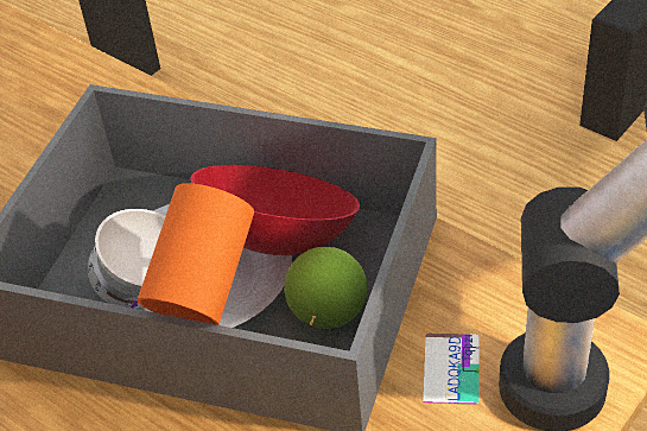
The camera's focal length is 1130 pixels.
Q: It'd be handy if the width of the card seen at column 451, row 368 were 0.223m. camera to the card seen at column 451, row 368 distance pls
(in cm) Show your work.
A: Physical size ≈ 5.3 cm
Edge pixels: (424, 369), (477, 369)
Size in the image = 477 - 424 = 53 px
Depth = focal length · physical size / size in the image = 1130 · 5.3 / 53 = 113.0 cm
